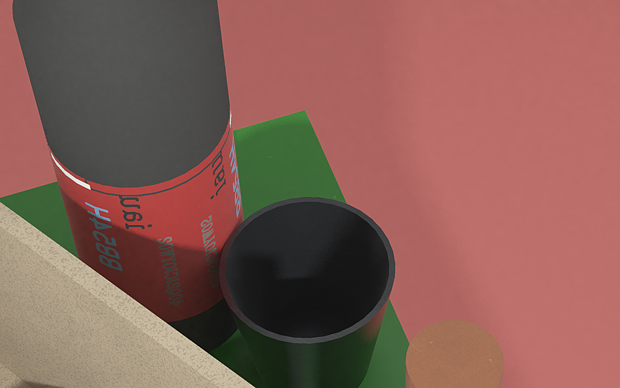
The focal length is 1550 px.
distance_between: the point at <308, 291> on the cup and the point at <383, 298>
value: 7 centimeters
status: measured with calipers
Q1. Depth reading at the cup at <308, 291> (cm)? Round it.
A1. 64

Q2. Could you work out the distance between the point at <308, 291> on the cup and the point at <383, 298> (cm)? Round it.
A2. 7

